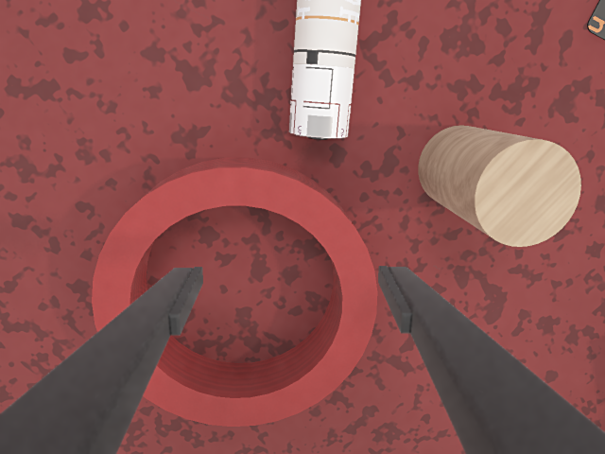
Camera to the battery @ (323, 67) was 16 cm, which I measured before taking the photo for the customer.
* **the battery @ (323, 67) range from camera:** 16 cm
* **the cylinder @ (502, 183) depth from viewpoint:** 14.2 cm
